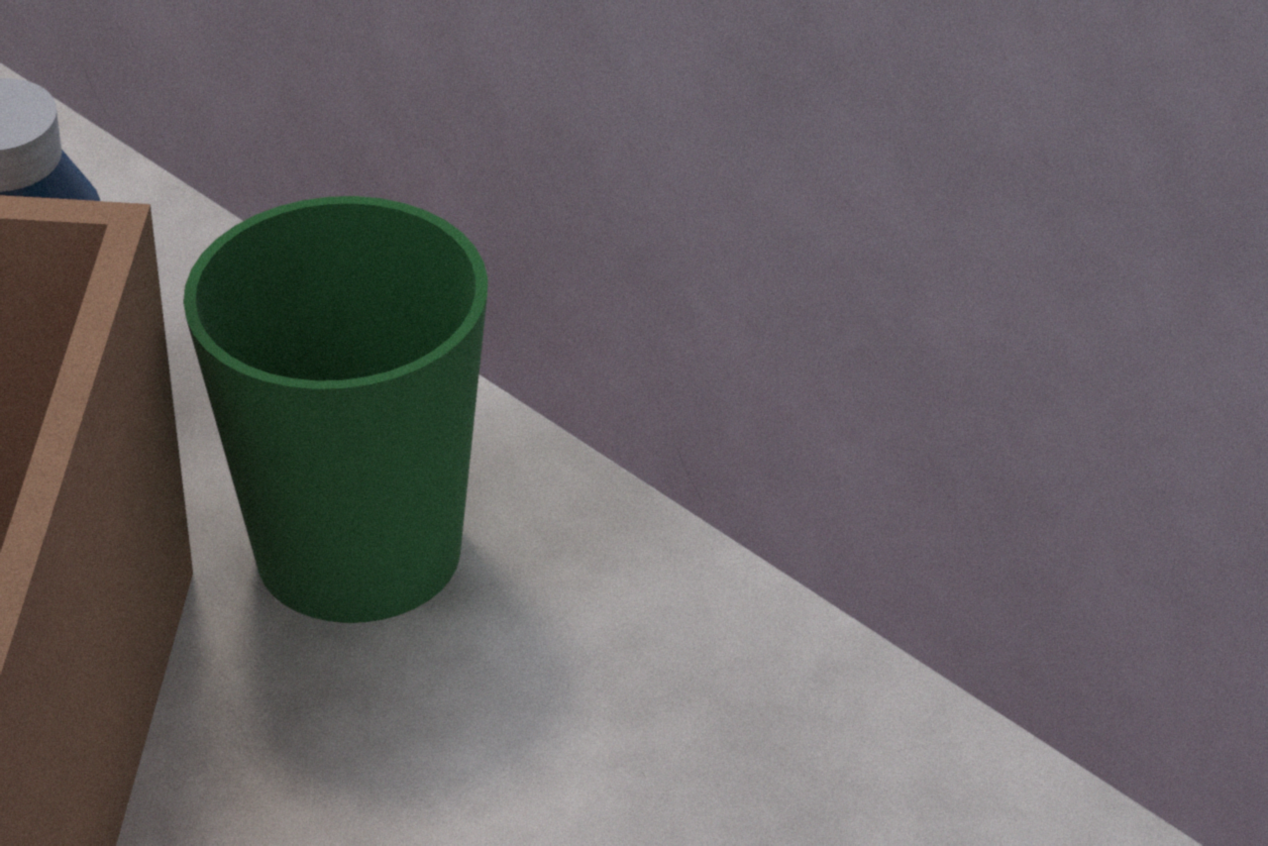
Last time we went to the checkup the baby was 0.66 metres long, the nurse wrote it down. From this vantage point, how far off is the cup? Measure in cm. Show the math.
Physical span: about 10.6 cm
Opposite edges: (309, 199), (423, 602)
Span in the image = sqrt((423 - 309)^2 + (602 - 199)^2) = 419 px
Focal length: about 5040 px
Distance from the camera = focal length * physical span / span in the image = 5040 * 10.6 / 419 = 127.5 cm
